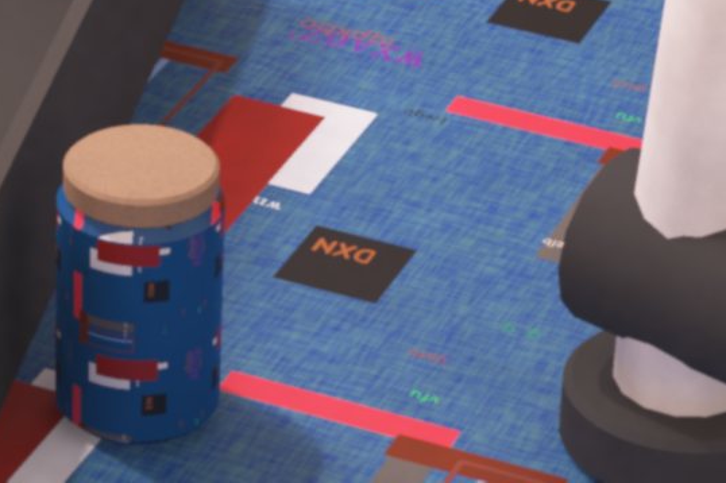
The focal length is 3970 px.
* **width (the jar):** 0.07m.
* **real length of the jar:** 0.14m.
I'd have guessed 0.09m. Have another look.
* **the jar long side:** 0.14m.
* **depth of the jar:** 1.76m.
